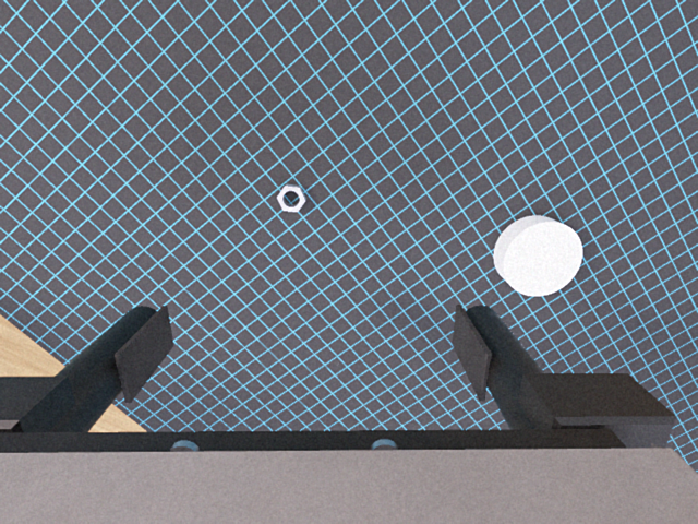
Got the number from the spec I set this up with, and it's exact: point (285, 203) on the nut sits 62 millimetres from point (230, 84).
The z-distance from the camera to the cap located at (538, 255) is 207 millimetres.
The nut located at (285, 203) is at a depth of 204 millimetres.
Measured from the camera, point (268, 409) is 256 millimetres away.
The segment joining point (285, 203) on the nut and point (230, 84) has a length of 62 millimetres.
